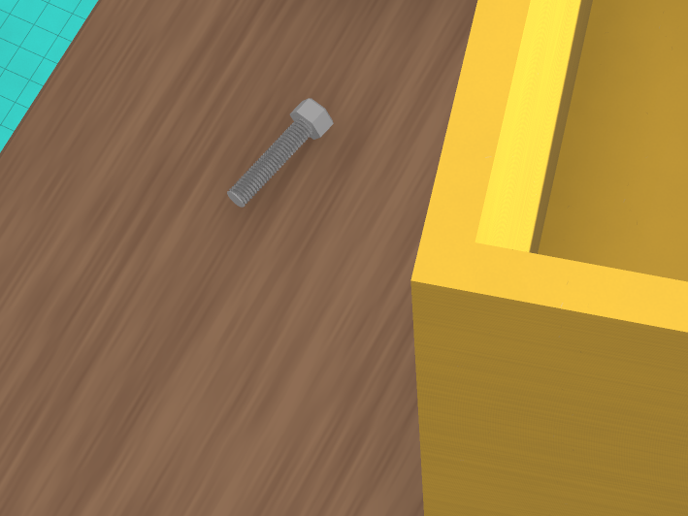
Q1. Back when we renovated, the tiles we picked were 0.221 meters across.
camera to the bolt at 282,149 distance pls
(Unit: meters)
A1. About 0.988 meters.

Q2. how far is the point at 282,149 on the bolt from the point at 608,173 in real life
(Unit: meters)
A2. About 0.113 meters.

